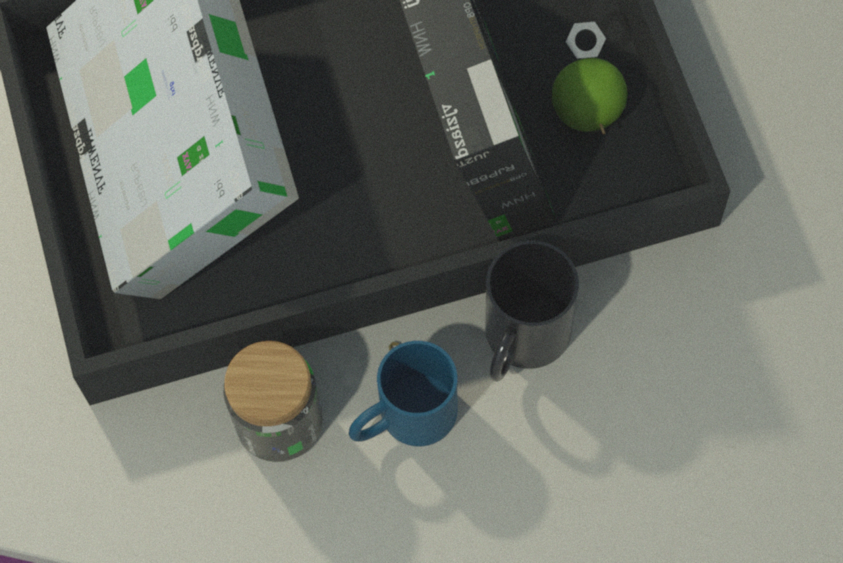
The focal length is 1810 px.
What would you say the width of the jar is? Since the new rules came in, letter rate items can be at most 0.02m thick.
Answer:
0.08m
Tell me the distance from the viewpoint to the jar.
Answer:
1.51m
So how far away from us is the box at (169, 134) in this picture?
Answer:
1.59m
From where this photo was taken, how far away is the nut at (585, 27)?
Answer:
1.68m
